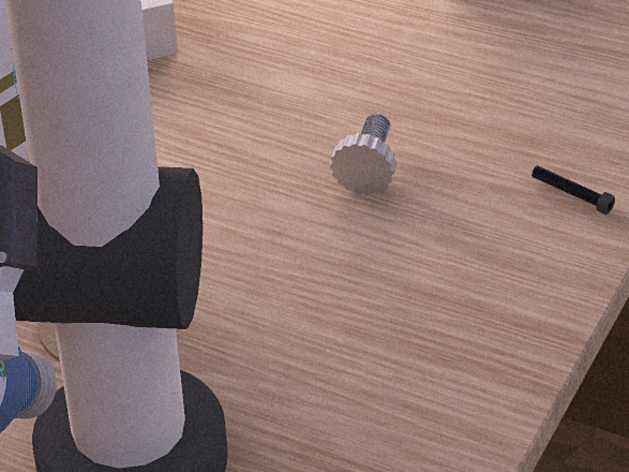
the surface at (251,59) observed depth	1.61 m
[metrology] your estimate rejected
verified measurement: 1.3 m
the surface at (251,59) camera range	1.3 m
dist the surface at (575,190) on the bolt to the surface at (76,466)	0.36 m
